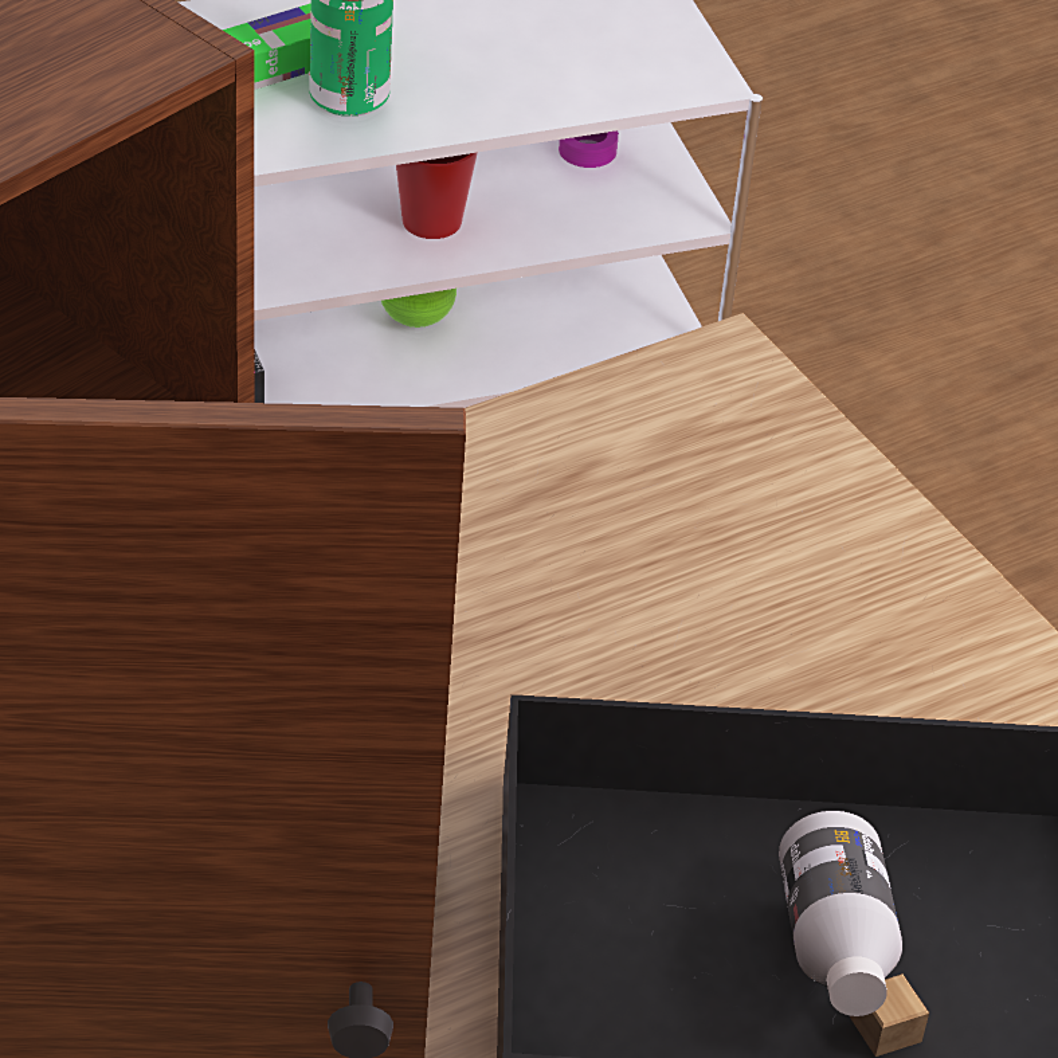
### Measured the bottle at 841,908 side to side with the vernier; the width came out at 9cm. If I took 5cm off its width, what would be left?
4cm

